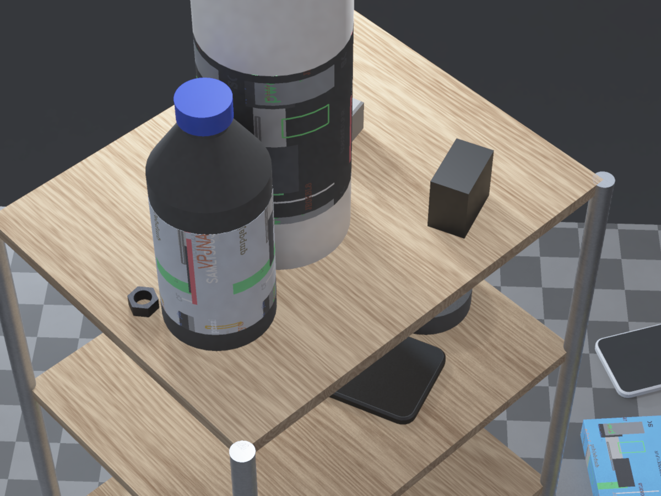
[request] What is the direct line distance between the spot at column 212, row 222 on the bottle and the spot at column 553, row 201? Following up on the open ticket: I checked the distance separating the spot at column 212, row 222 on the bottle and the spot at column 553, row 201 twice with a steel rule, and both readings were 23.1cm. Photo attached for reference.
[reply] 23.1cm
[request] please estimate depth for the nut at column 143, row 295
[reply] ~85.3cm
